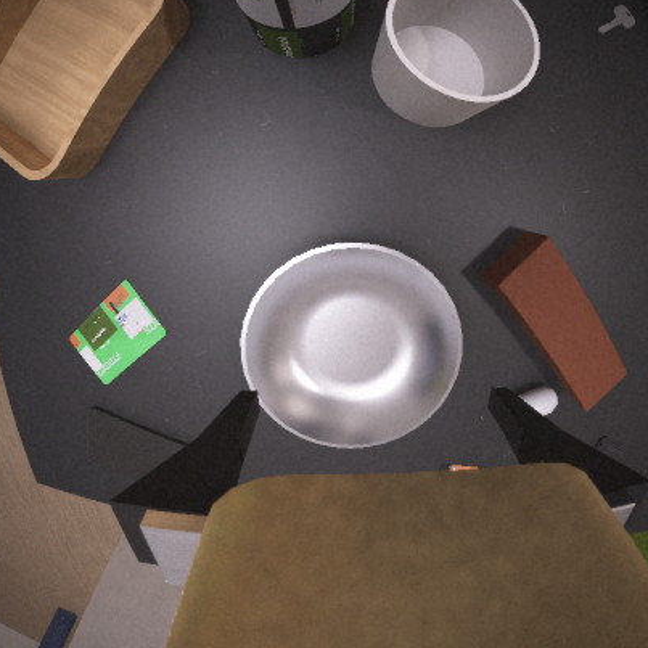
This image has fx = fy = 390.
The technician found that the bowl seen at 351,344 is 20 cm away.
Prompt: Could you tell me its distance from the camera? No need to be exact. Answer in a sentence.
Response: It's 20 cm, as stated.

